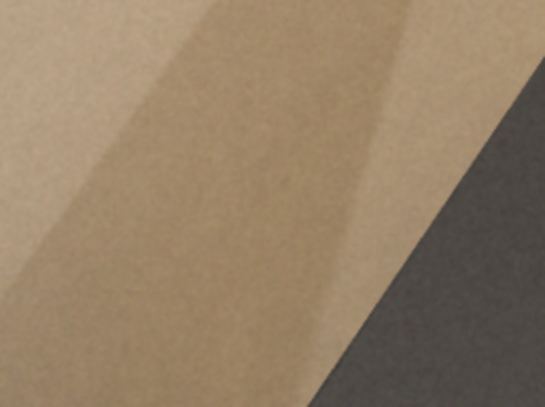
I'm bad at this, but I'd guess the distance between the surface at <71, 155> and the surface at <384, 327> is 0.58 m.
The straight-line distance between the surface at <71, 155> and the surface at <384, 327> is 0.17 m.
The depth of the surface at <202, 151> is 1.86 m.
